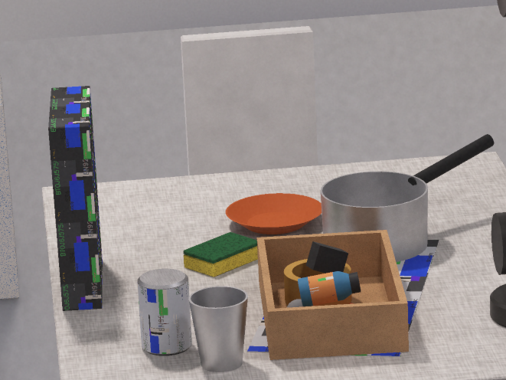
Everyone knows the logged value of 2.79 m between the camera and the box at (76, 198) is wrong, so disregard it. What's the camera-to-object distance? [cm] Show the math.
Physical span ≈ 6.5 cm
Edges: (54, 199), (97, 196)
Span in the image = √((97 - 54)² + (199 - 196)²) = 43 px
Focal length ≈ 2530 px
Depth = focal length × physical span / span in the image = 2530 × 6.5 / 43 = 382.4 cm
